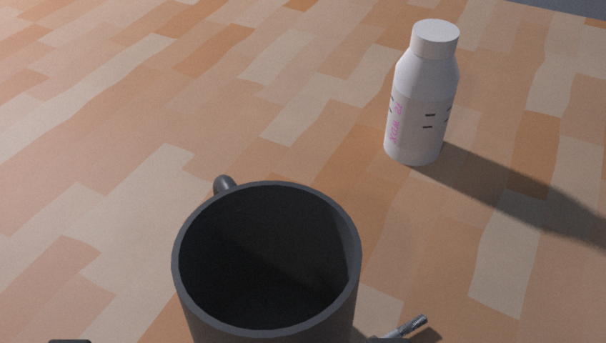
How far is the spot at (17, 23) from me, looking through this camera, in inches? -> 20.8 inches
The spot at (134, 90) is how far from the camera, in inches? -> 17.4 inches
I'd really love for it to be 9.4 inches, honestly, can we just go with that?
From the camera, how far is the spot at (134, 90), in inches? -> 17.4 inches
